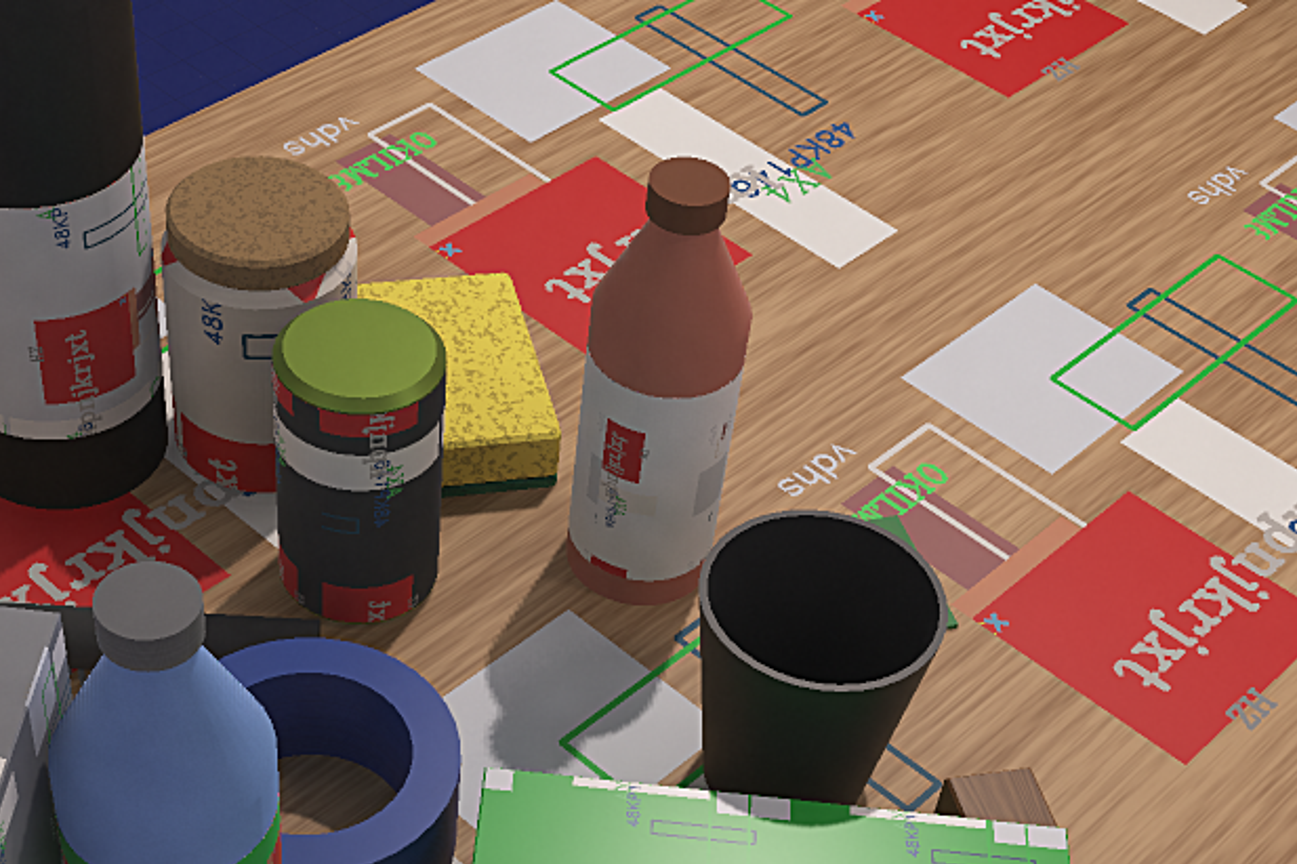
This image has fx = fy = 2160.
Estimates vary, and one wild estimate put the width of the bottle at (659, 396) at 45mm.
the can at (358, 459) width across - 64mm
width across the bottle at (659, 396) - 60mm
